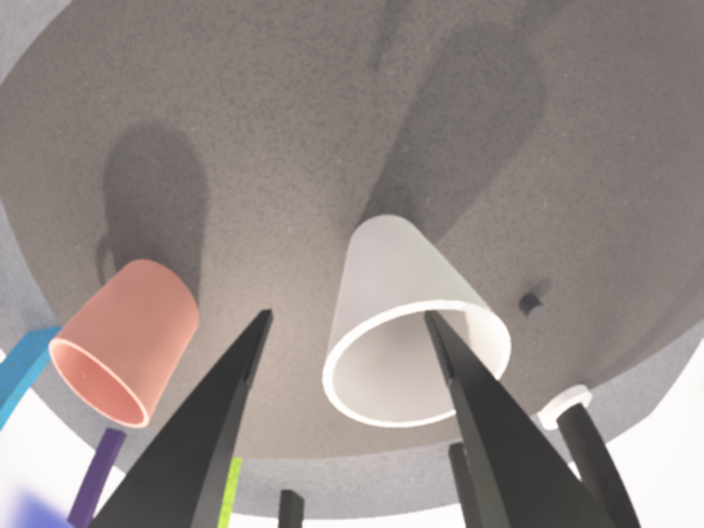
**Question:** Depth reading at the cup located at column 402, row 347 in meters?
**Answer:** 0.16

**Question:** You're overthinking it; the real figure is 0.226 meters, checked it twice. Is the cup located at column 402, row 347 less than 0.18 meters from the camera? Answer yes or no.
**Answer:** No.

